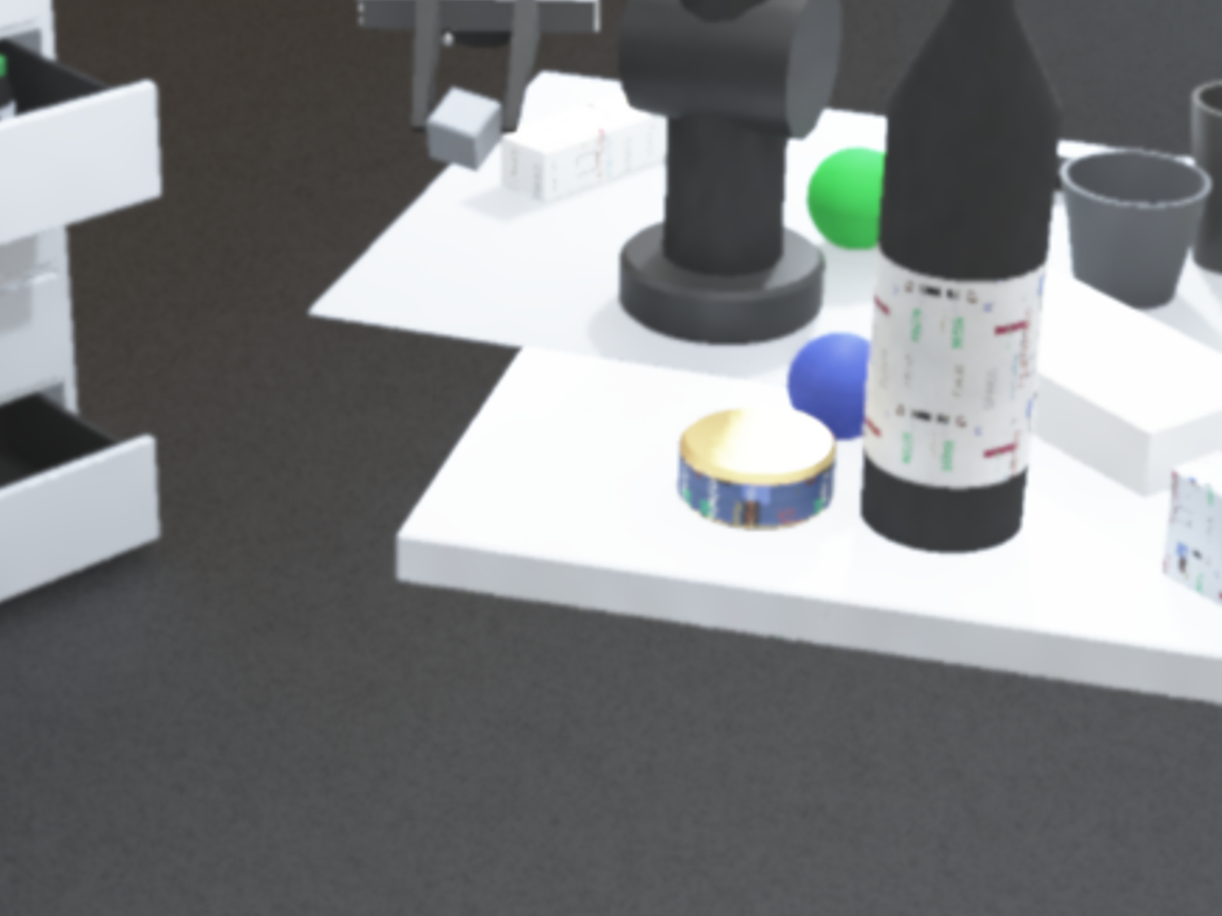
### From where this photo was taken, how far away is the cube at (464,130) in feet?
4.5

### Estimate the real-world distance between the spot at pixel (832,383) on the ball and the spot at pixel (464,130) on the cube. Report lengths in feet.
1

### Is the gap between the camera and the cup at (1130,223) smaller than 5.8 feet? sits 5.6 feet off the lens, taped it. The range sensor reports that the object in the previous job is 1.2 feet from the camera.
yes

